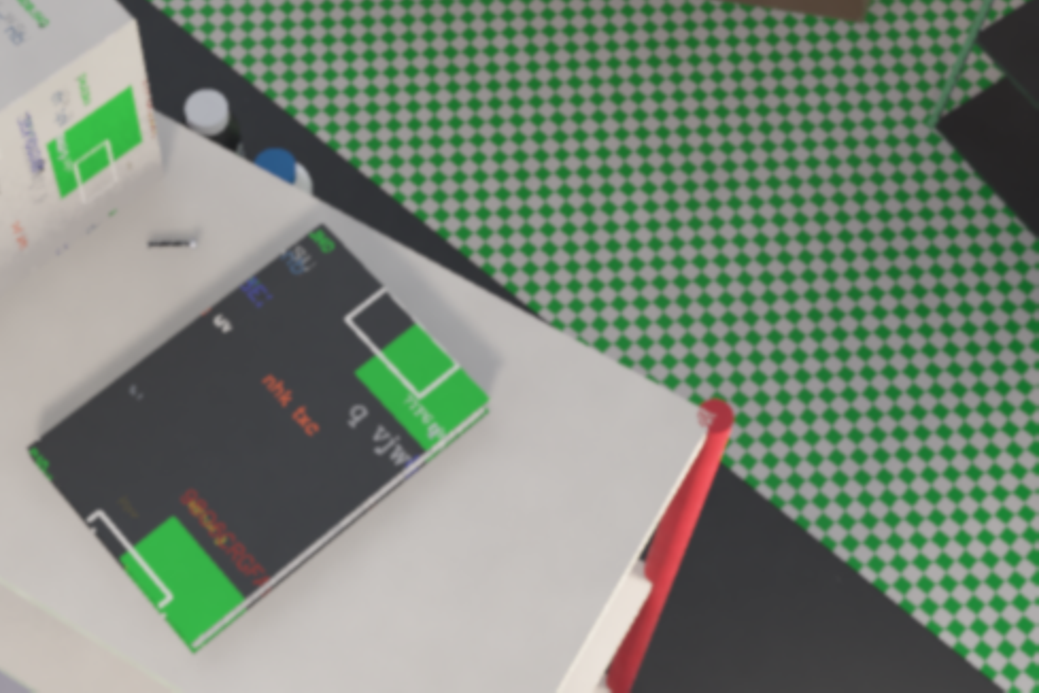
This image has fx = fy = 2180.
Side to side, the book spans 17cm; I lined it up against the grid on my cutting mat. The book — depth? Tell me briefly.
137.9cm from the camera.
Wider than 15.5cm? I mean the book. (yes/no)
yes
